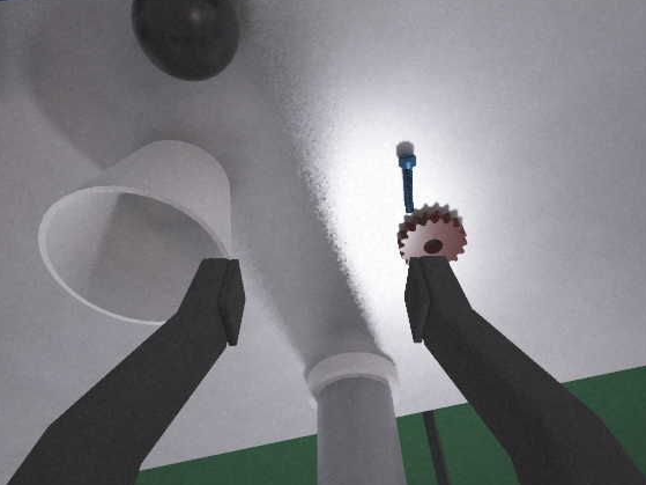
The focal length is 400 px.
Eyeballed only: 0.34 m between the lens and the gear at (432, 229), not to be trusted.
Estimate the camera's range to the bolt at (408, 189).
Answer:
0.256 m
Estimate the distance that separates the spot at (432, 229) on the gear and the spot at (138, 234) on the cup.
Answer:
0.194 m
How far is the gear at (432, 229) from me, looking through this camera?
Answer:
0.275 m
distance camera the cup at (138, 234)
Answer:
0.257 m
